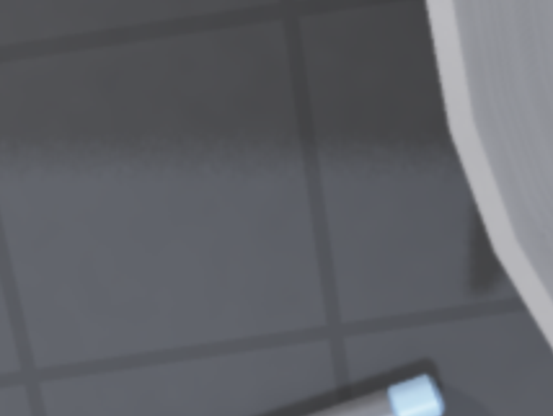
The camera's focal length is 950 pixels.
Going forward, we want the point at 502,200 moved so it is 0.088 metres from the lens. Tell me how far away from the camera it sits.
The point at 502,200 sits 0.119 metres from the camera.
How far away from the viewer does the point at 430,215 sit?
Measured from the camera, the point at 430,215 is 0.171 metres away.
